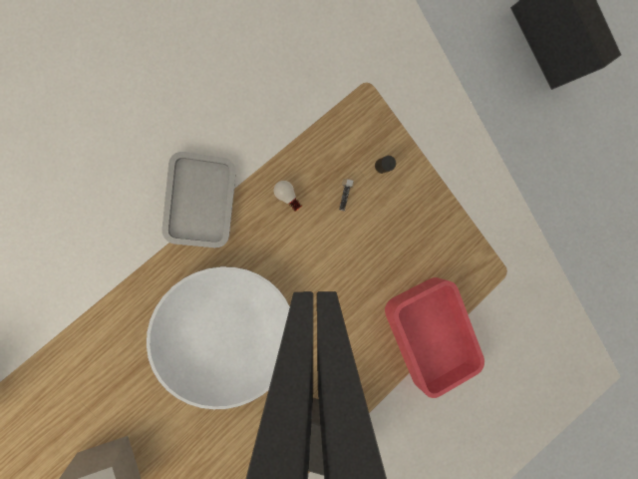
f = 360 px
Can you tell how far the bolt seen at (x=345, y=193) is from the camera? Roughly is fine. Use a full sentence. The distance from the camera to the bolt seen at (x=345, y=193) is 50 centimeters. The z-distance from the camera to the bolt seen at (x=345, y=193) is 50 centimeters.
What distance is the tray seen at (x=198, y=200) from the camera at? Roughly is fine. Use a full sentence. The distance between the lens and the tray seen at (x=198, y=200) is 46 centimeters.
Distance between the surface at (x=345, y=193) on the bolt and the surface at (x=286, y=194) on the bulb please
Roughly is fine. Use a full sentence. The distance from the surface at (x=345, y=193) on the bolt to the surface at (x=286, y=194) on the bulb is 9 centimeters.
